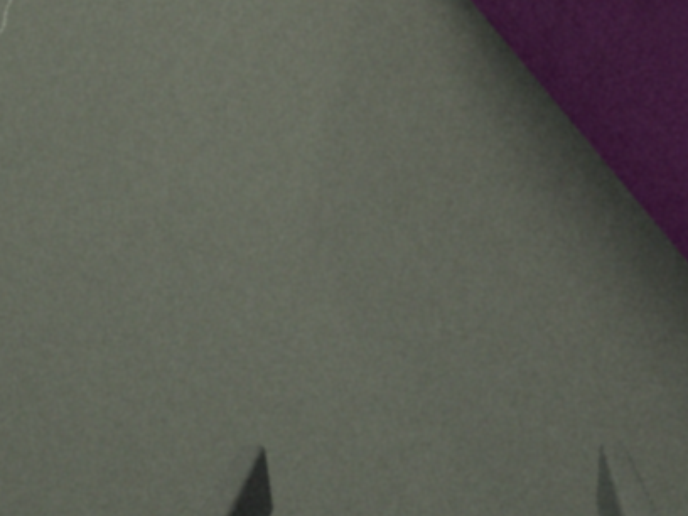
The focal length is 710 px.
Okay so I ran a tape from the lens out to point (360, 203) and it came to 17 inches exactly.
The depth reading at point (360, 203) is 17 inches.
